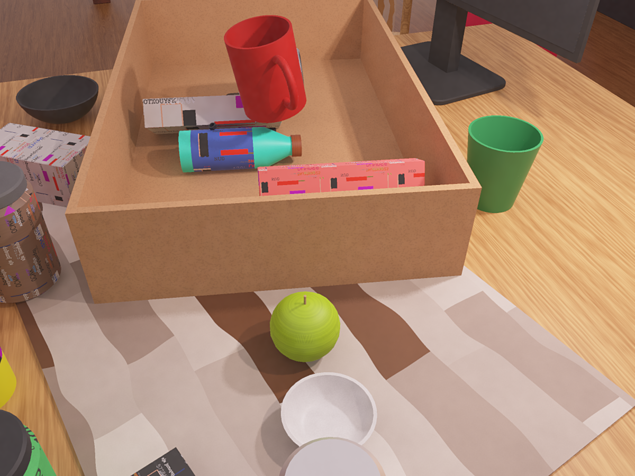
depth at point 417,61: 1095 mm
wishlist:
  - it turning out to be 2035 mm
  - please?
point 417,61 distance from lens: 1095 mm
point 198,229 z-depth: 578 mm
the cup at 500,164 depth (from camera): 701 mm
